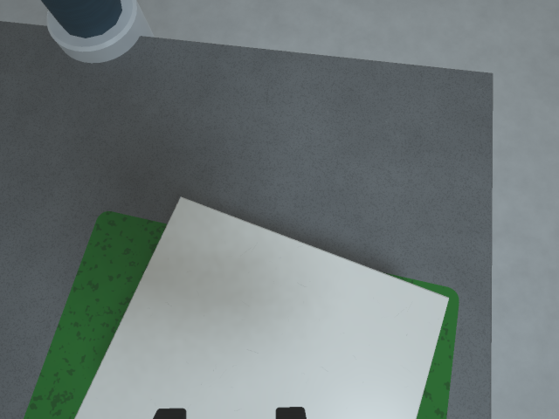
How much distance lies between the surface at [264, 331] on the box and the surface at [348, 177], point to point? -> 6.6 inches
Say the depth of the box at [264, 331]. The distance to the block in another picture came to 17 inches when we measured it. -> 9.4 inches
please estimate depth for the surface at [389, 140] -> 14.1 inches
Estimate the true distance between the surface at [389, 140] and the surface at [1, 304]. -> 14.3 inches
